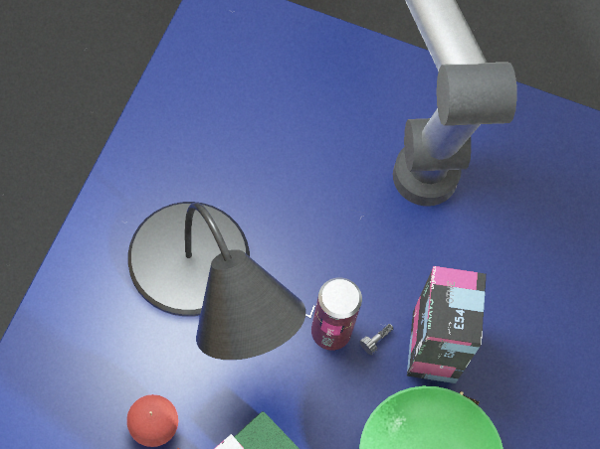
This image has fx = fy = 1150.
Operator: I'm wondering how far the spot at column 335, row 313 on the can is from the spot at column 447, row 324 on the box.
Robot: 13cm
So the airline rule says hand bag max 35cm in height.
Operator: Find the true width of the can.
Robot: 5cm
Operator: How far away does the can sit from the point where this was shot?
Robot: 138cm
